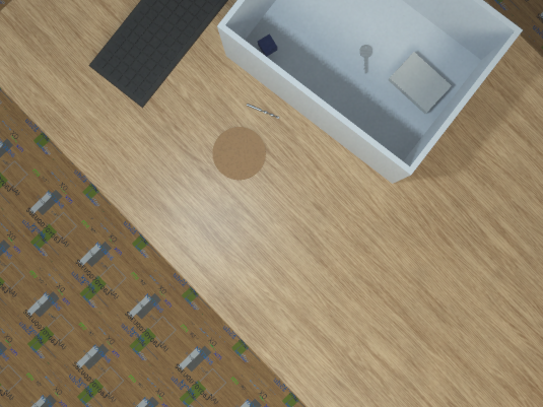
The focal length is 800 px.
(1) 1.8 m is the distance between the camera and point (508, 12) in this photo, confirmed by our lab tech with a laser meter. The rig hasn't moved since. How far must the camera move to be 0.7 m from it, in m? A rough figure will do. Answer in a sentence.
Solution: Going by the figure you gave, it's 1.1 m.
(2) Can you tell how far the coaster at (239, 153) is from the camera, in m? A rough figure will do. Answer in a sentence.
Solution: The depth is 1.1 m.
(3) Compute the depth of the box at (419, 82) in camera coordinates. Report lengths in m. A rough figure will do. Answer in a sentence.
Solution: The camera is 1.1 m from the box at (419, 82).
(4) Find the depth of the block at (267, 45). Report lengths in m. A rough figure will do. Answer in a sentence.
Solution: It's 1.1 m away.
